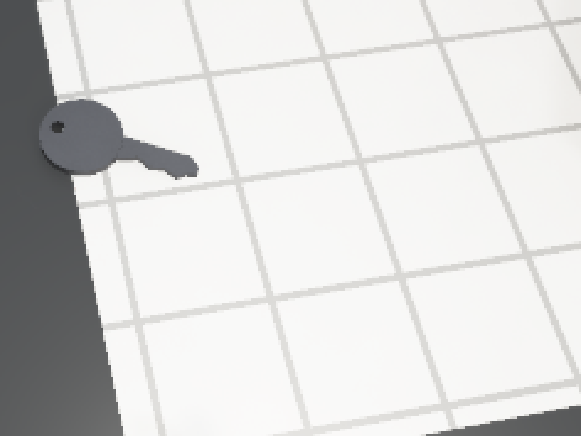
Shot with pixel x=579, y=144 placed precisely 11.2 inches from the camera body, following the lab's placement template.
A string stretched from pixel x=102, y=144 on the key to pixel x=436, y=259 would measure 3.8 inches.
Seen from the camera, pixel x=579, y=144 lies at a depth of 11.2 inches.
